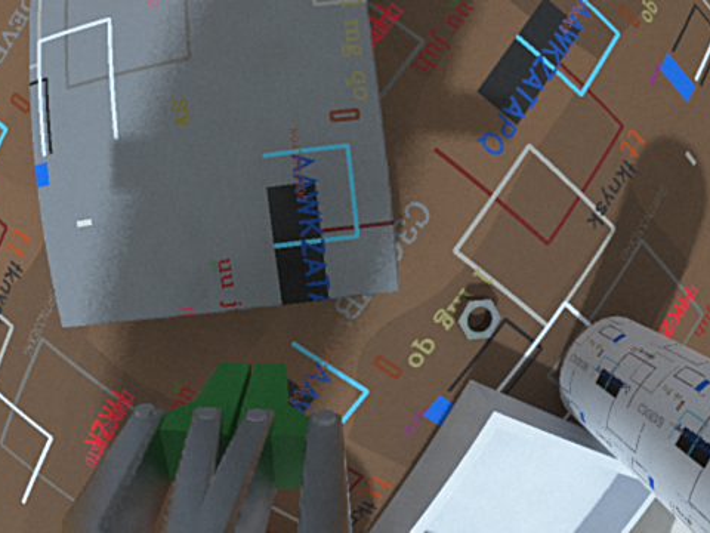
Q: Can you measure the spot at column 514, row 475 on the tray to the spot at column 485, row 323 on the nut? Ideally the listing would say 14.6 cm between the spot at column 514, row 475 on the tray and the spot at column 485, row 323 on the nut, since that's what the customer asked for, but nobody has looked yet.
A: 8.5 cm
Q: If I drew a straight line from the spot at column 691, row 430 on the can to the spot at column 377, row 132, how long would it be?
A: 13.8 cm
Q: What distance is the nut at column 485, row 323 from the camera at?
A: 18.6 cm
